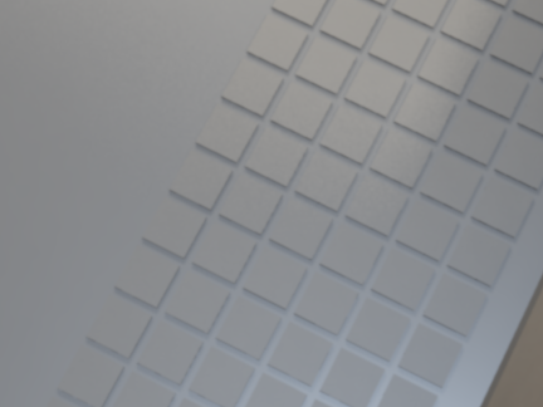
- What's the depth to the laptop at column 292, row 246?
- 434 mm
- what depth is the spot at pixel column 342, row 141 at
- 446 mm
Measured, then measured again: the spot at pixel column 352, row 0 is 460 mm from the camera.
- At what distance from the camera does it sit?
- 460 mm
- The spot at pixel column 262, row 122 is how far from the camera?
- 447 mm
